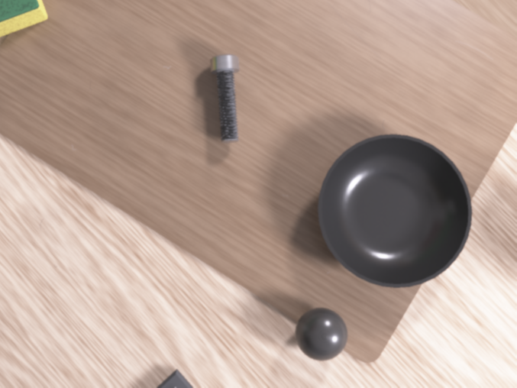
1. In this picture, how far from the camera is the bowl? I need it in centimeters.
67 cm
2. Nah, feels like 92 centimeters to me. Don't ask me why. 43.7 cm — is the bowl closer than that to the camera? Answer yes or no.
no
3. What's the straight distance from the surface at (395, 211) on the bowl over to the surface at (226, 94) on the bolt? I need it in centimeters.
17.5 cm
